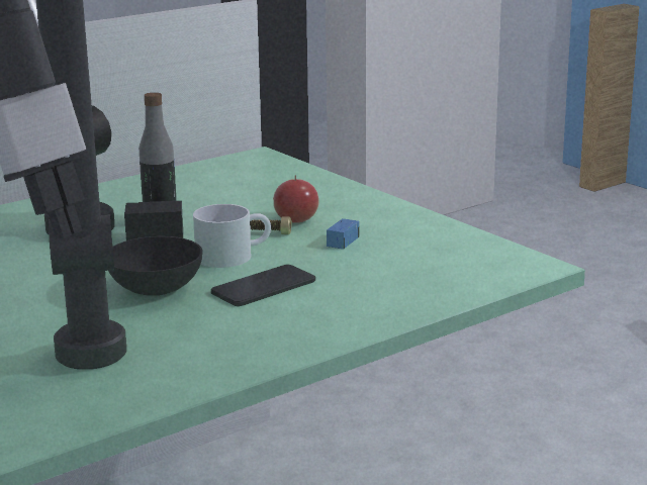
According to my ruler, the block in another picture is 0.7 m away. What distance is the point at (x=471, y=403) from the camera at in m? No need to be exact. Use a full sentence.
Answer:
The camera sees the point at (x=471, y=403) at a depth of 3 m.
